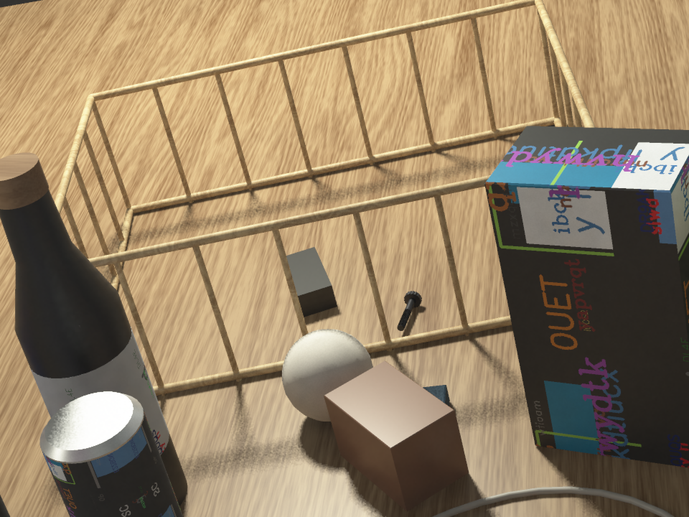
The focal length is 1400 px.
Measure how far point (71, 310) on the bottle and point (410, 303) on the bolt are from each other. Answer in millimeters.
About 275 mm.
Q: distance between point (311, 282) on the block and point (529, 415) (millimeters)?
About 235 mm.
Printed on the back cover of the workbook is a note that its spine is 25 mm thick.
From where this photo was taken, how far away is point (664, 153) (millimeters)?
About 702 mm.
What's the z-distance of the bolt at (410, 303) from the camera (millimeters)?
About 947 mm.
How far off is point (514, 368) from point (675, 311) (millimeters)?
About 182 mm.
